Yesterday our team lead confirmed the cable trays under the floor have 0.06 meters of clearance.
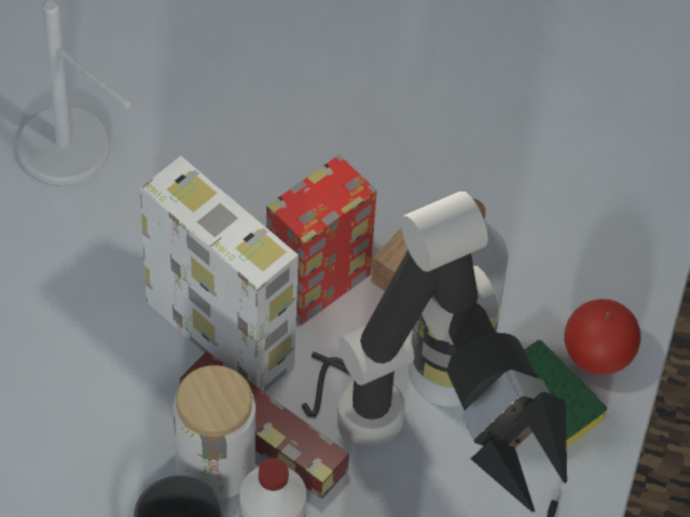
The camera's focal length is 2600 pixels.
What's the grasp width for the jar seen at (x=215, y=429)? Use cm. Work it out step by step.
Depth ≈ 263.3 cm
Edges: (175, 432), (254, 432)
Size in pixels = 254 - 175 = 79 px
True size = depth * size in pixels / focal length = 263.3 * 79 / 2600 = 8.0 cm
